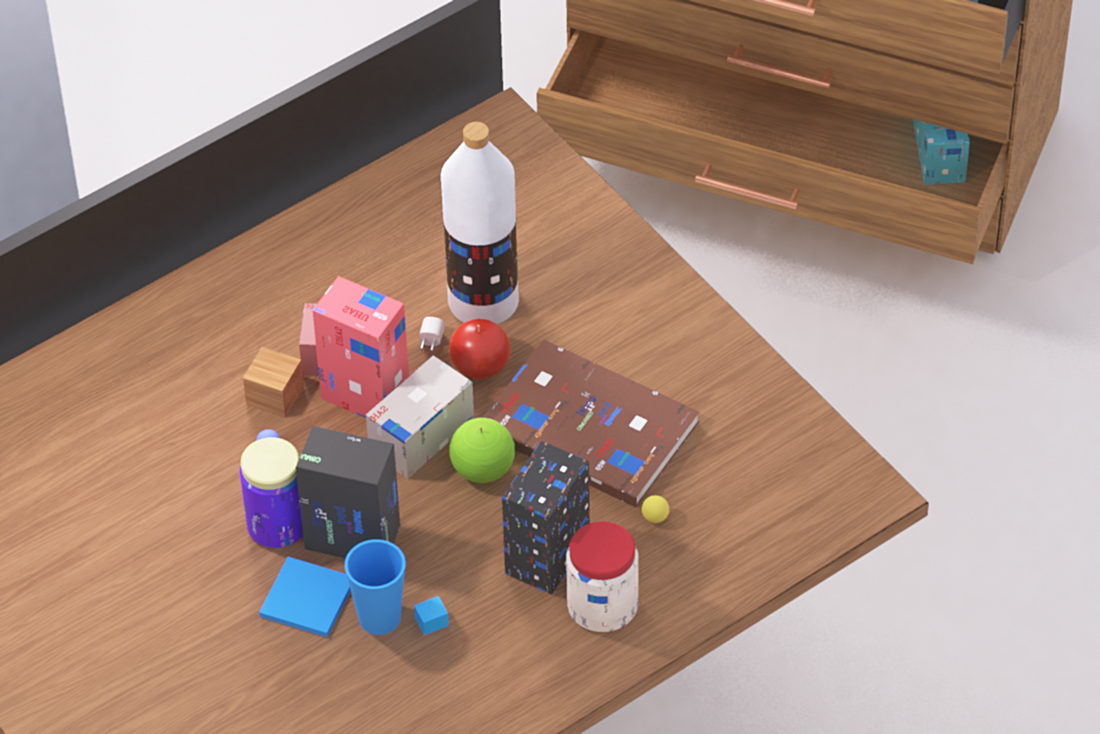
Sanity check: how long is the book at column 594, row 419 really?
Along its longest axis, the book at column 594, row 419 measures 0.23m.

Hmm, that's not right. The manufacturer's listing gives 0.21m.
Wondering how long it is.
The span of the book at column 594, row 419 along its longest direction is 0.21m.

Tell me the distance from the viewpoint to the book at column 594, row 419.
The distance from the camera to the book at column 594, row 419 is 4.28m.

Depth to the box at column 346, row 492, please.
The box at column 346, row 492 is at a depth of 4.09m.

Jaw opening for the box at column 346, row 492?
The physical width of the box at column 346, row 492 comes out to 0.11m.

